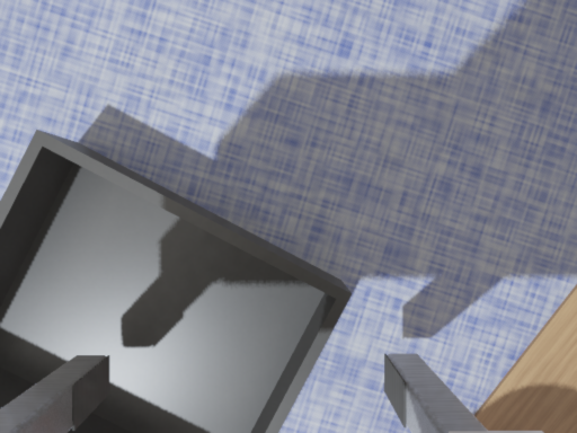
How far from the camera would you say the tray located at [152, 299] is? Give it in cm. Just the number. 14.9
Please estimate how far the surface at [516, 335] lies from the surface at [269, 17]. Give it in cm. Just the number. 18.4
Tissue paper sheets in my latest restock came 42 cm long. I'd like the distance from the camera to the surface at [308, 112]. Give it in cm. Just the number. 15.1
